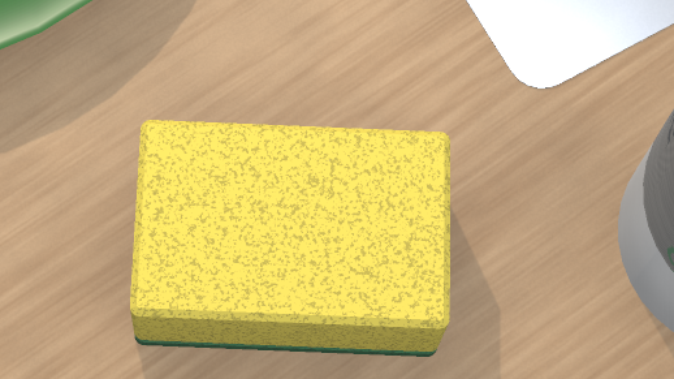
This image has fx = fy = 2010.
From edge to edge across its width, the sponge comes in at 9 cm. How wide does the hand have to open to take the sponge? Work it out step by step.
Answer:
Real size ≈ 9.0 cm (given)
So the width is 9.0 cm.
